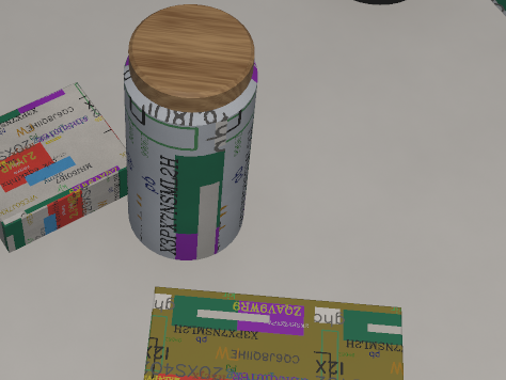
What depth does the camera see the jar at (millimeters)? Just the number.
579

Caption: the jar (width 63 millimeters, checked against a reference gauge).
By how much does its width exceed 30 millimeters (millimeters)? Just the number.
33

